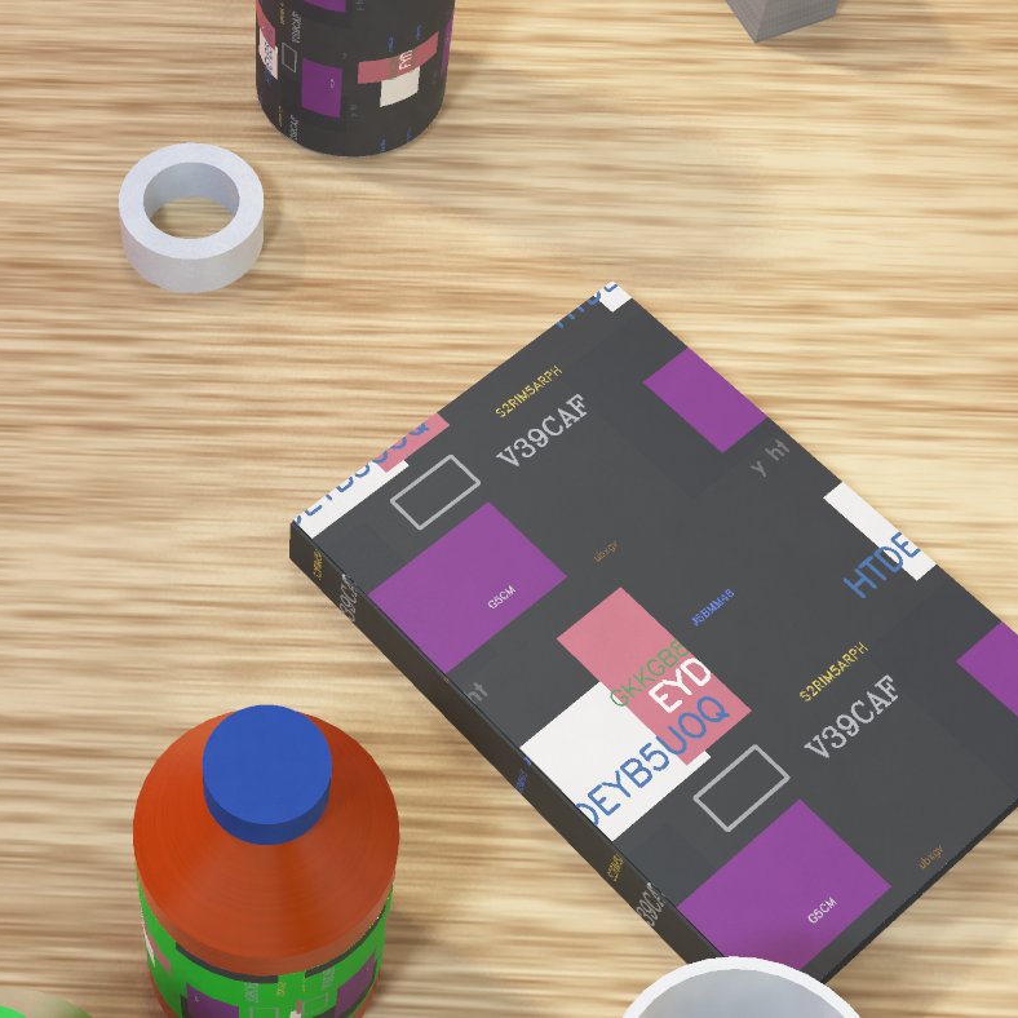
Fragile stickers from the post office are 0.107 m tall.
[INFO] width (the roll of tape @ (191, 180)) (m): 0.047
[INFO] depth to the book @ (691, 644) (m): 0.658
